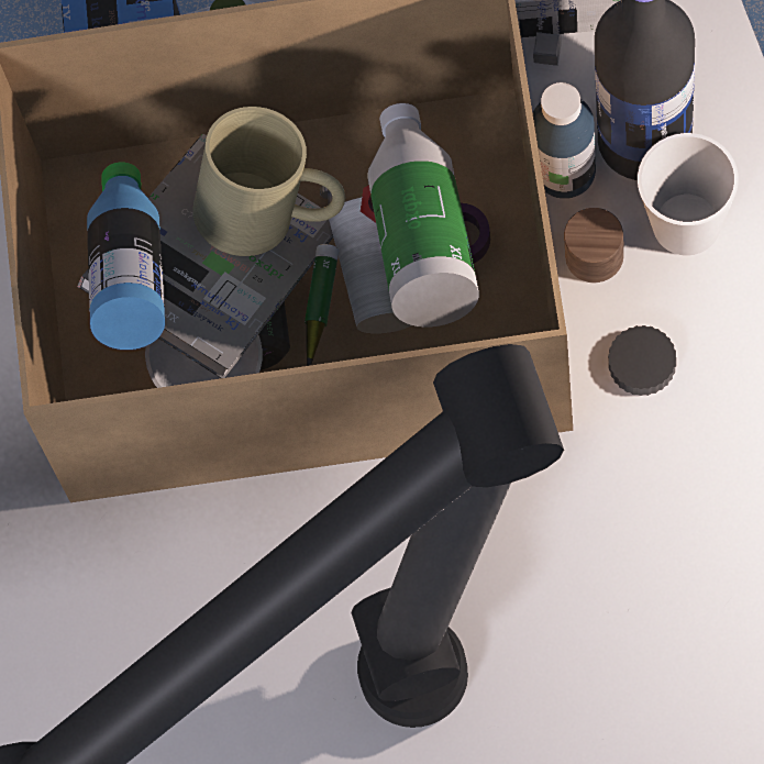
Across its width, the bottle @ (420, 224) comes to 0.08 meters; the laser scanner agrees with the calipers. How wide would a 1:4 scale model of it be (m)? It works out to 0.02 meters.
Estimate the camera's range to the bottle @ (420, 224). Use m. It's 3.24 meters away.
